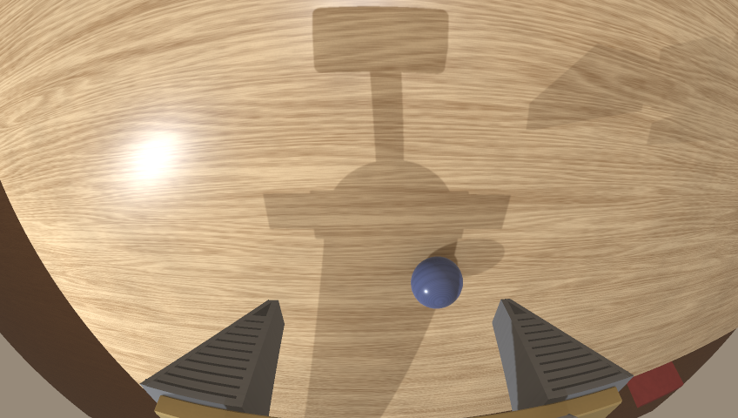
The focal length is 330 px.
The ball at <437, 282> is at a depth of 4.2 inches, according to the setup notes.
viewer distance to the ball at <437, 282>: 4.2 inches
